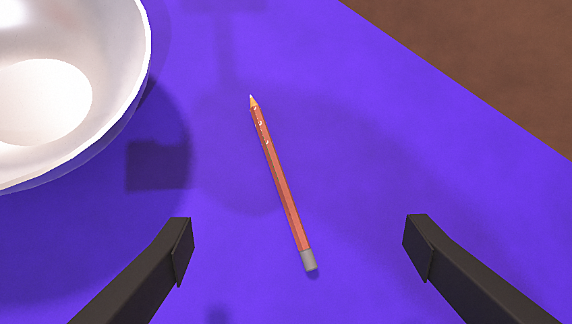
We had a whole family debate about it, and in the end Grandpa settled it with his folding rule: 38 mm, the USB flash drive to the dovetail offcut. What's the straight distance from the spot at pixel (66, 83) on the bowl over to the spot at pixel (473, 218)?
328 mm.

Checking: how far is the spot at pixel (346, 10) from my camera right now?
312 mm.

